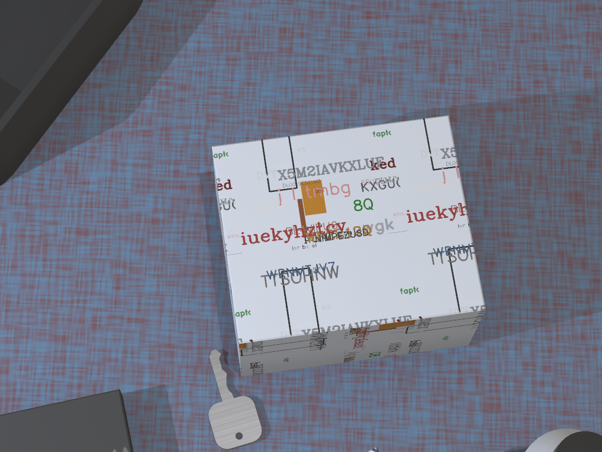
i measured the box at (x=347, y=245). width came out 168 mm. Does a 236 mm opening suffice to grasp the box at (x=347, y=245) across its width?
Yes
